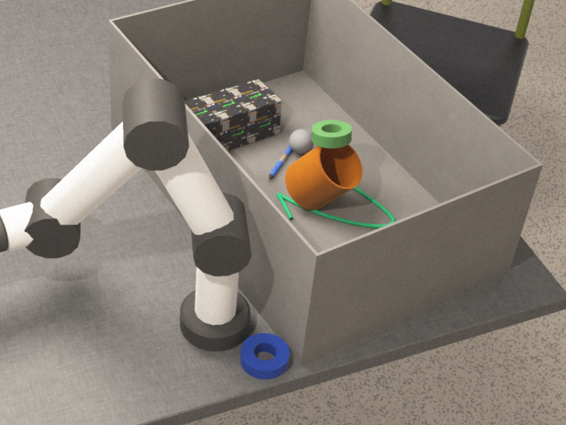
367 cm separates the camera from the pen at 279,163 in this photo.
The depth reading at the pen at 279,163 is 367 cm.
